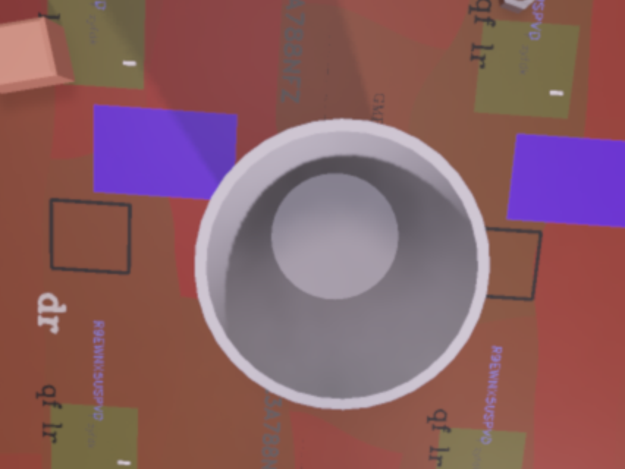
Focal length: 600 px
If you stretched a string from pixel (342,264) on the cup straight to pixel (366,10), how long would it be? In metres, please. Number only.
0.095
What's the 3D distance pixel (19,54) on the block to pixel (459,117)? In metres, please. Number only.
0.16
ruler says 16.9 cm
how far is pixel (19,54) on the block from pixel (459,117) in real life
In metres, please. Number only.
0.169
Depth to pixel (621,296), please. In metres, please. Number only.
0.251
